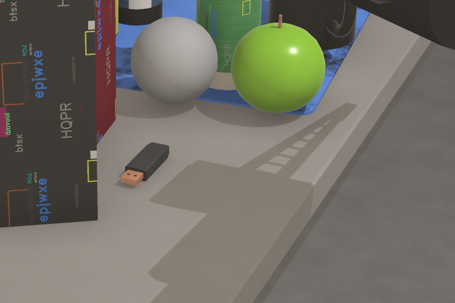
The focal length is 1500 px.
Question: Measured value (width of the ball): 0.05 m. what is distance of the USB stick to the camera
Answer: Around 0.81 m.

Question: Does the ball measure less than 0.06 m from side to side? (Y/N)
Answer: Y.

